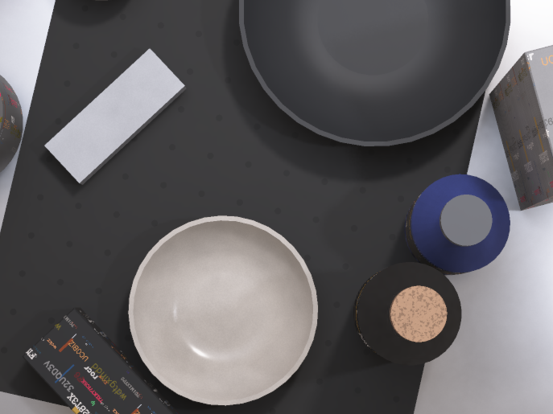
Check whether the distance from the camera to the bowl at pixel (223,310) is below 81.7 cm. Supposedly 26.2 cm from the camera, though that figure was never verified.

No

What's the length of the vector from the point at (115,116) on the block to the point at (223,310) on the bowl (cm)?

Straight line: 14.3 cm.

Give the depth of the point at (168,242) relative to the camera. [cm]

I'd estimate 126.6 cm.

